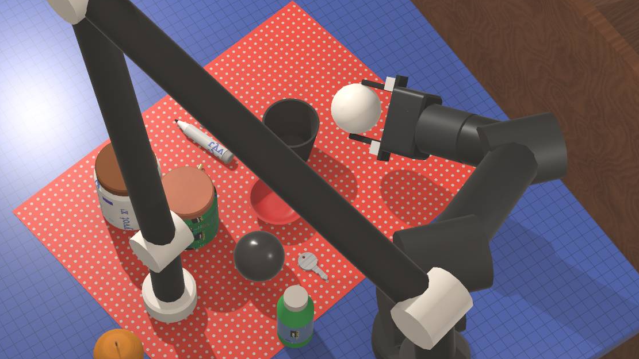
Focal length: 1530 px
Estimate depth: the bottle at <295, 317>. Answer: It's about 1.9 meters away.
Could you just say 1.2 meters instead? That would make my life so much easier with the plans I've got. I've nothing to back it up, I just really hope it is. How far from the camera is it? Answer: Estimated at 1.9 meters.
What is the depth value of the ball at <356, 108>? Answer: Looks like 2 meters.
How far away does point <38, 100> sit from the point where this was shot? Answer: Around 2.1 meters.
